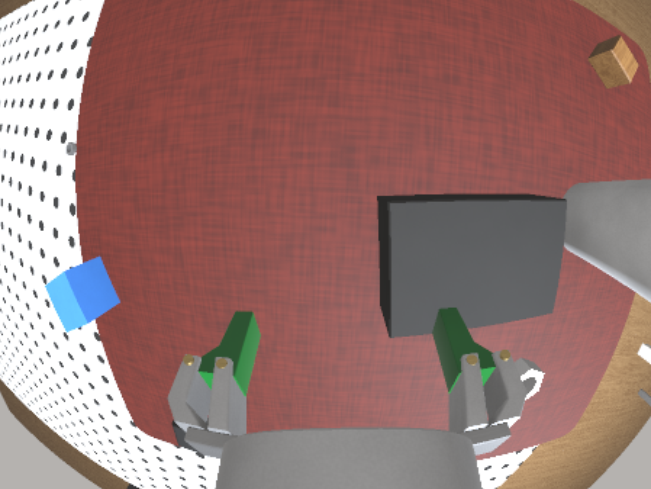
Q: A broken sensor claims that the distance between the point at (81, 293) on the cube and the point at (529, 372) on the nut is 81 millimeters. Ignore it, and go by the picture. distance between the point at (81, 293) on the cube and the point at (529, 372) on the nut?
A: About 326 millimeters, straight-line.
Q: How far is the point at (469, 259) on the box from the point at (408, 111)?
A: My estimate is 87 millimeters.
